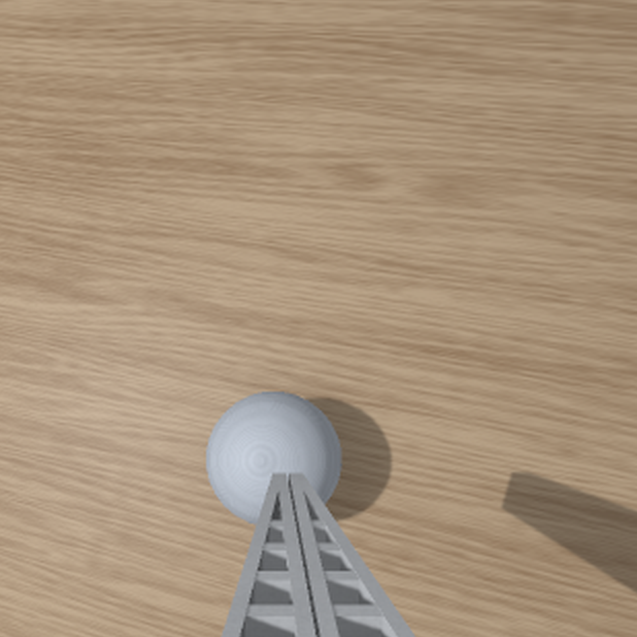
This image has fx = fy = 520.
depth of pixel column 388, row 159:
31.7 cm
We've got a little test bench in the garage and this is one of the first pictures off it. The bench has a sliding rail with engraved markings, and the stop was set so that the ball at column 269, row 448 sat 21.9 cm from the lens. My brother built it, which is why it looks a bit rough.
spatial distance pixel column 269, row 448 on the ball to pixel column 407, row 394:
9.6 cm
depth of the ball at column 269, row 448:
21.9 cm
